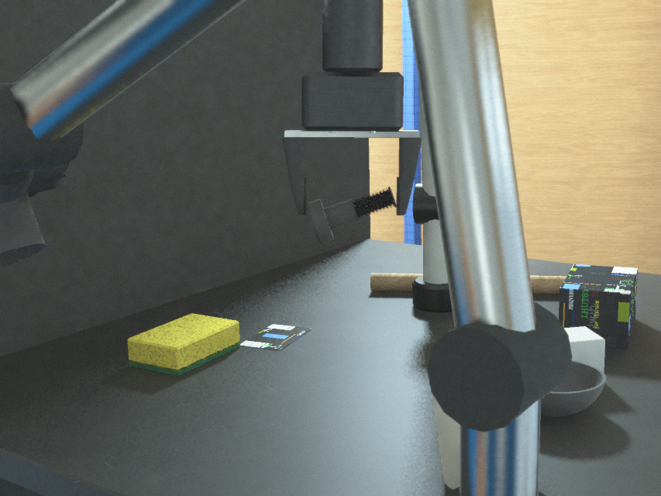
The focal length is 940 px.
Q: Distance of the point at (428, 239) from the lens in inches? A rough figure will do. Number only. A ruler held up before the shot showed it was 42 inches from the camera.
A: 42
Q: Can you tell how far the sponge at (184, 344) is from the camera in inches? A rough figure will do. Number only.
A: 35
